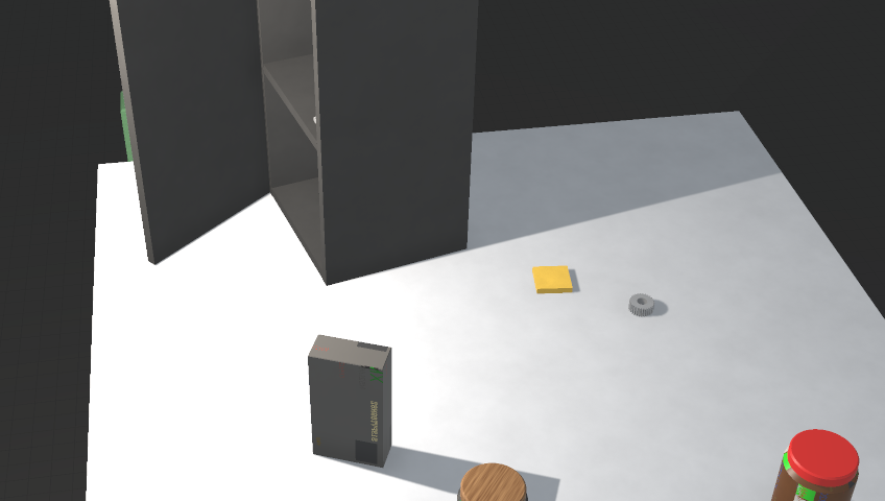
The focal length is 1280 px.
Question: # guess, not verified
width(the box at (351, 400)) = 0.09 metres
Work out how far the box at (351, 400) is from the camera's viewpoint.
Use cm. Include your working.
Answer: True span ≈ 9.4 cm
Endpoints: (310, 400), (390, 400)
Apparent span = 390 - 310 = 80 px
Depth = focal length · true span / apparent span = 1280 · 9.4 / 80 = 150.4 cm
